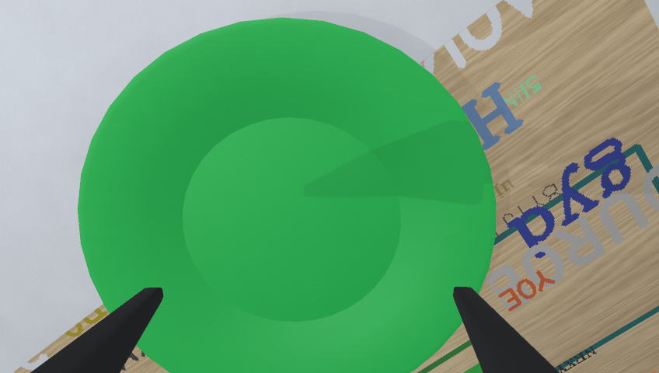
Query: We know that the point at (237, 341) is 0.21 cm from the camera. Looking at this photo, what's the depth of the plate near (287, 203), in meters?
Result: 0.2 m
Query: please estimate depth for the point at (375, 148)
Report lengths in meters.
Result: 0.193 m
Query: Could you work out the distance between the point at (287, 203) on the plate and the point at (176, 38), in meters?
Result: 0.09 m
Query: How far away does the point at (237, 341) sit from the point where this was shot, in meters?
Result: 0.21 cm can't be right. It looks like about 0.214 m.
